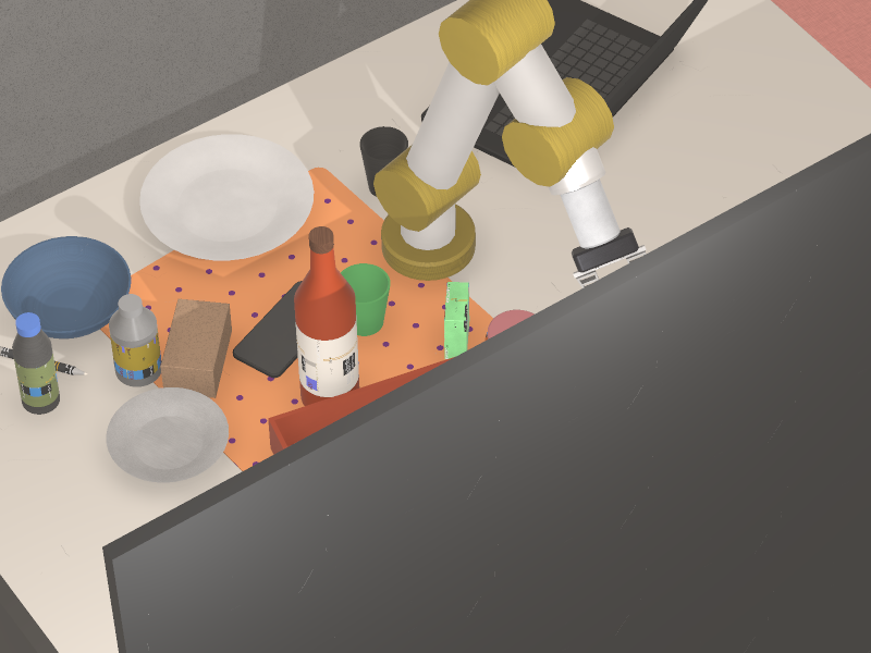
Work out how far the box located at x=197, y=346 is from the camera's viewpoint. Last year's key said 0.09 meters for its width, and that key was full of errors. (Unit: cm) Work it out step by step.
Physical size ~ 7.5 cm
Edge pixels: (168, 338), (225, 352)
Size in the image = sqrt((225 - 168)**2 + (352 - 338)**2) = 59 px
Focal length ~ 3040 px
Distance = focal length * physical size / size in the image = 3040 * 7.5 / 59 = 386.4 cm
